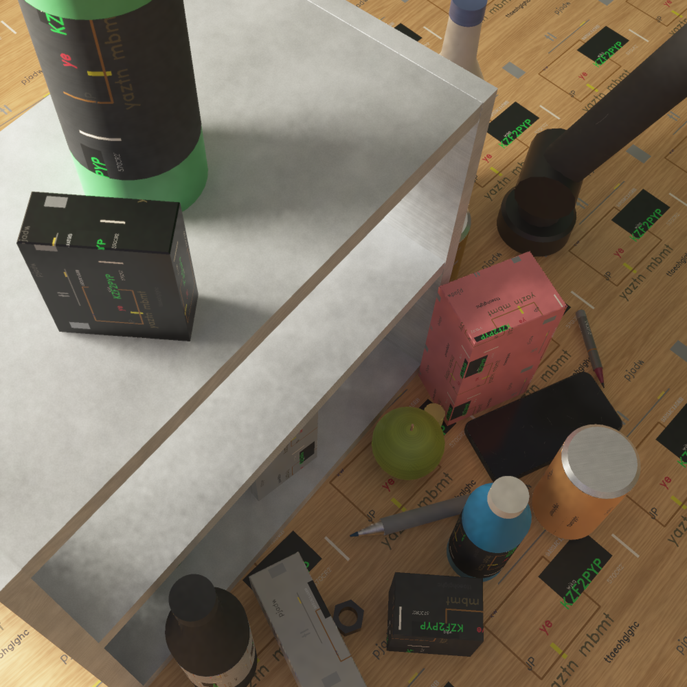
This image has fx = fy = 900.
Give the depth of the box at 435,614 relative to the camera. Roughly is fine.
Approx. 29 inches.
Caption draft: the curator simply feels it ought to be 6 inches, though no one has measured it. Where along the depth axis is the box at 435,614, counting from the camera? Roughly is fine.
Approx. 29 inches.
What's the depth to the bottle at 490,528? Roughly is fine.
Approx. 28 inches.
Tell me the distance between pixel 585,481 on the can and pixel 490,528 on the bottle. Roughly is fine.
Approx. 4 inches.
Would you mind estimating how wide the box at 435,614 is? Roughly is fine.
Approx. 3 inches.
